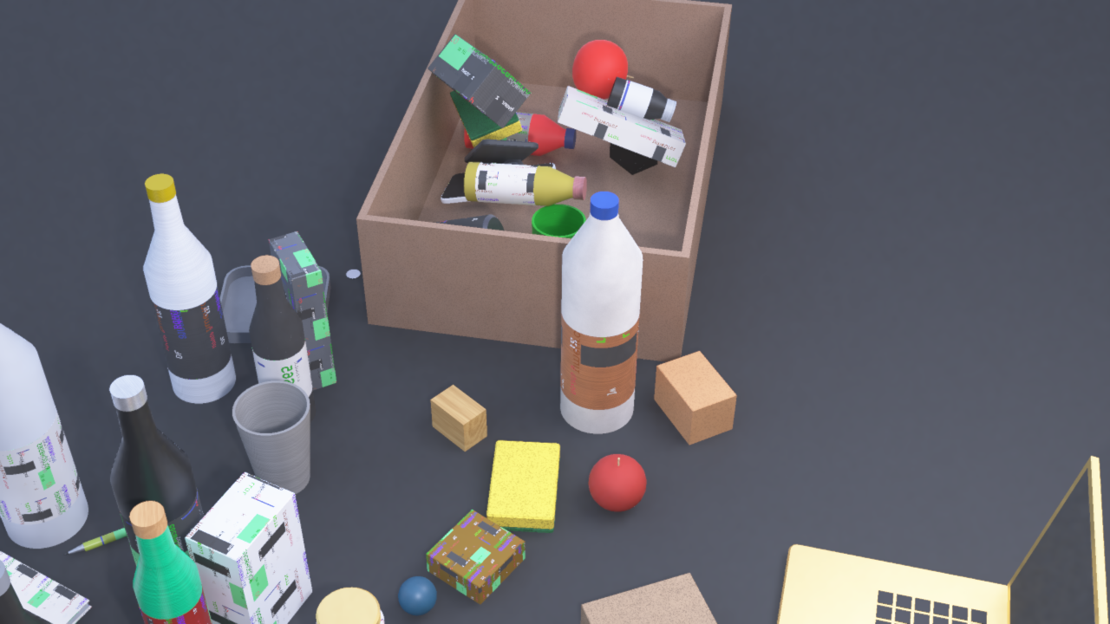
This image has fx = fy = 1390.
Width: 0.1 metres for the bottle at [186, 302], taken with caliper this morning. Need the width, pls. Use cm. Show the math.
True size = 10.0 cm (as stated)
No estimate is needed, so the answer is 10.0 cm.
